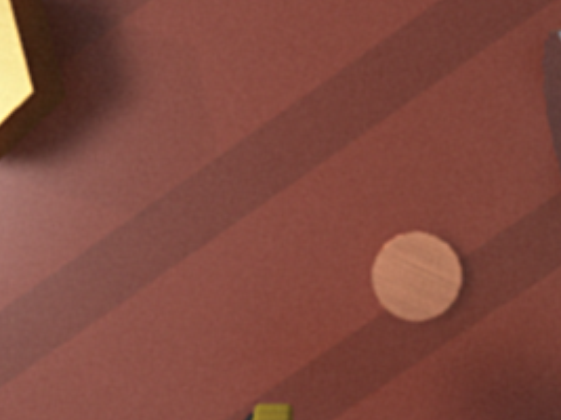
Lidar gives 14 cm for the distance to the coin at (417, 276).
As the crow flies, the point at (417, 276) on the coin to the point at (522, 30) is 4.2 cm.
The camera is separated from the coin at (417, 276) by 14 cm.
